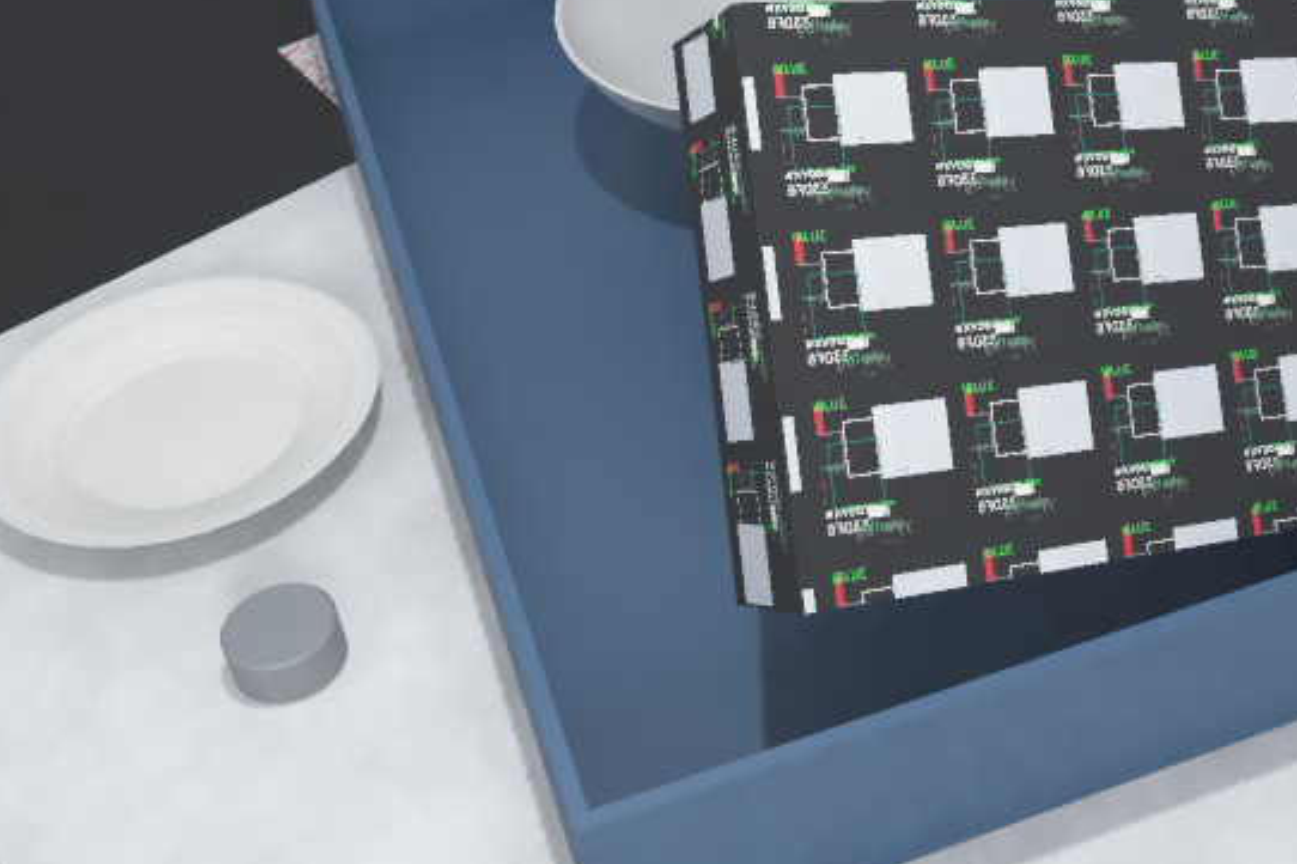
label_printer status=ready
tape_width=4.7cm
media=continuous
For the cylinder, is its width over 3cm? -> Yes.
